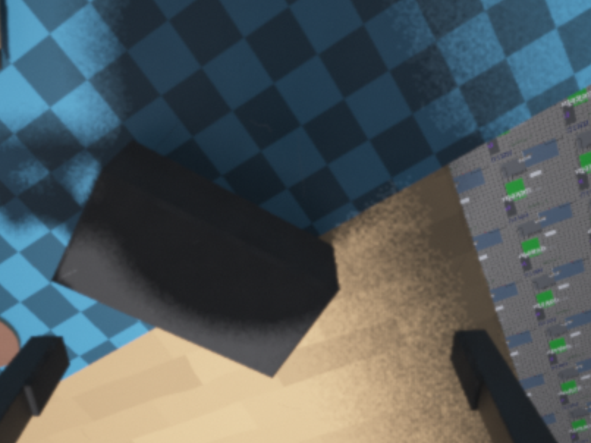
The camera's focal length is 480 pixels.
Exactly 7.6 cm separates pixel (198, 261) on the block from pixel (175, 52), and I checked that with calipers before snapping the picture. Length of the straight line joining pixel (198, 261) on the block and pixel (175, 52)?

7.6 cm

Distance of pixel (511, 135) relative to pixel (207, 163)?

around 128.2 cm

